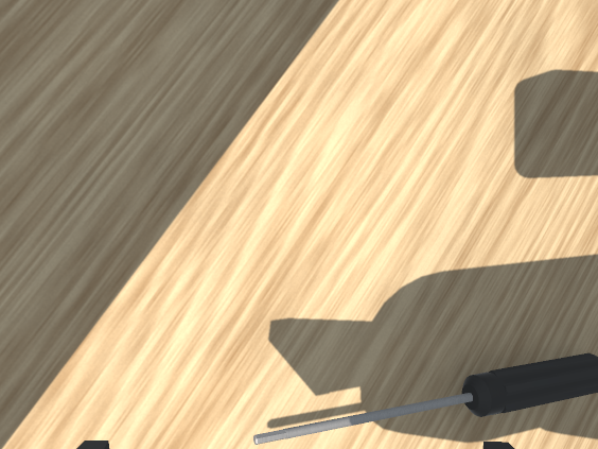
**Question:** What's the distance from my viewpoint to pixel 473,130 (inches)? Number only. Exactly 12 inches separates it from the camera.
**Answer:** 12

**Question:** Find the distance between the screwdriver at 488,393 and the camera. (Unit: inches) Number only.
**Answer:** 11.2

